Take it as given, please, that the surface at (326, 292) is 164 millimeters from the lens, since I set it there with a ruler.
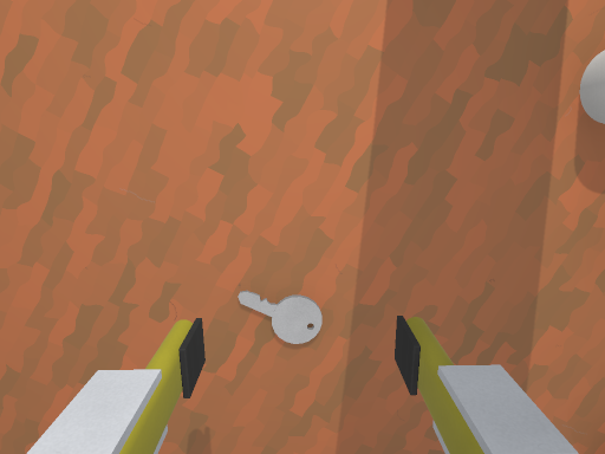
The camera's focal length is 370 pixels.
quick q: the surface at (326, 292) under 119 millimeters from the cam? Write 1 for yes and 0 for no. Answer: 0
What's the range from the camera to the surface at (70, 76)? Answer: 142 millimeters from the camera.
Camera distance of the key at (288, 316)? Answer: The depth is 163 millimeters.
